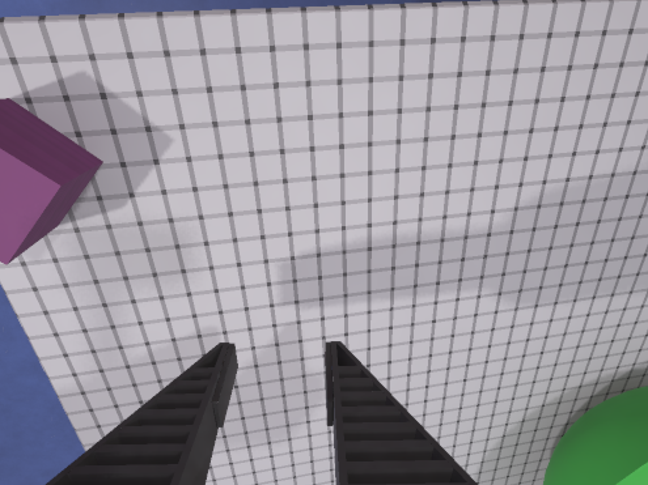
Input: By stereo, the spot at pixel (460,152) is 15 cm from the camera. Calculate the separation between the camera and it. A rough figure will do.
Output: 15 cm
